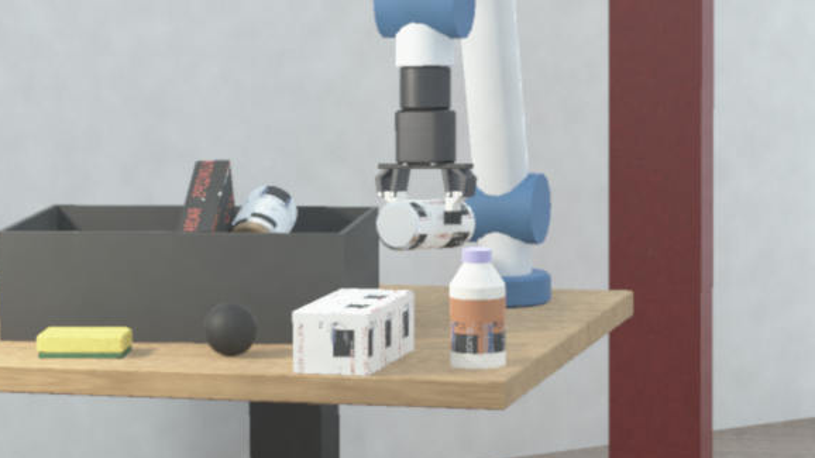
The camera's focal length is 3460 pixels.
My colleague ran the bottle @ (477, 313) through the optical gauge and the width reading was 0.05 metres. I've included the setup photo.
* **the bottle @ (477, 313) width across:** 0.05 metres
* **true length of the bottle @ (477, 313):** 0.11 metres
